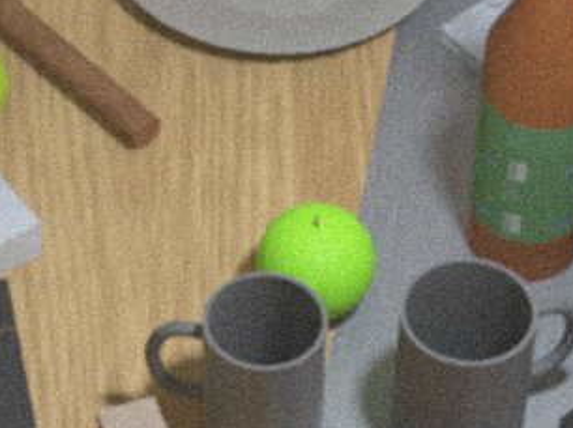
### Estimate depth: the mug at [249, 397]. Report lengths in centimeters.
199 centimetres

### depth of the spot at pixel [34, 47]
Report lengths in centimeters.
225 centimetres

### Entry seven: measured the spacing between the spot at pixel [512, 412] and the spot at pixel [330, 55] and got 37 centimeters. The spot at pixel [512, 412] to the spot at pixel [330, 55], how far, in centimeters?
37 centimetres

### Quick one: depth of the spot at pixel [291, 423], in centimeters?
208 centimetres

